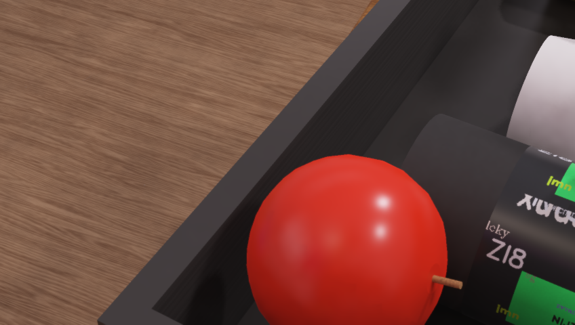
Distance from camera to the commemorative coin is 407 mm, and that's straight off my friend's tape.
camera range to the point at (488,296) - 356 mm
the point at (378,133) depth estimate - 482 mm
